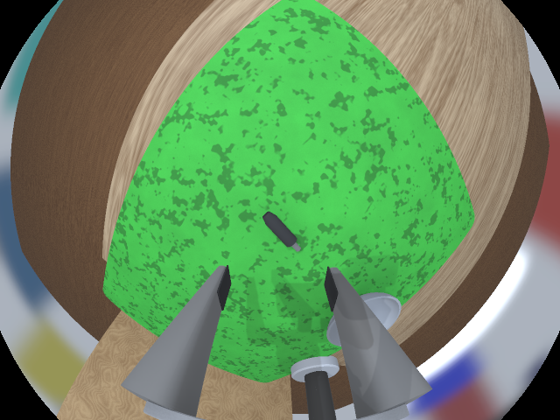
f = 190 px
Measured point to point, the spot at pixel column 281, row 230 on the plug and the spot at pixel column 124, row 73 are 151.1 centimeters apart.
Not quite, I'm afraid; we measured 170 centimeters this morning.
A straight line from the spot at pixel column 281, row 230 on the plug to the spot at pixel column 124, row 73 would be 170 centimeters long.
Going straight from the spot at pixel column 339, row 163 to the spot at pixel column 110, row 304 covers 294.9 centimeters.
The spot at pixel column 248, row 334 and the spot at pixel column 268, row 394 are 47.3 centimeters apart.
